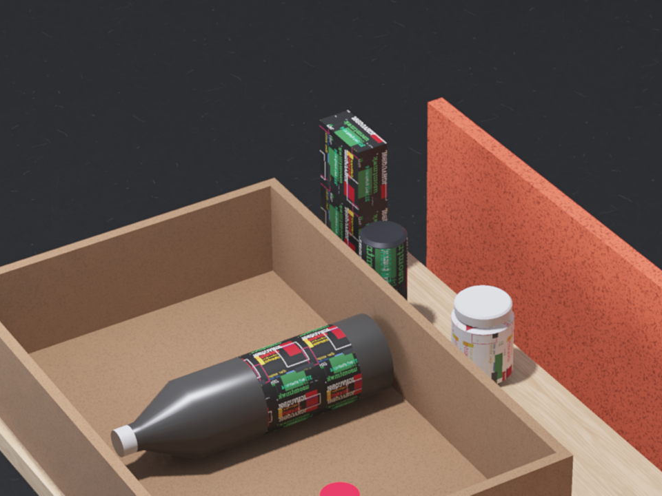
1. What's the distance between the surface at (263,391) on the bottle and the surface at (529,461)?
0.3 meters
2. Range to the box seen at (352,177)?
3.28 meters
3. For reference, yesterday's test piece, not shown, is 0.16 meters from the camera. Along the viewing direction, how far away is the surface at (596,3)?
5.25 meters
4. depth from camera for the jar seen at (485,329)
3.16 meters
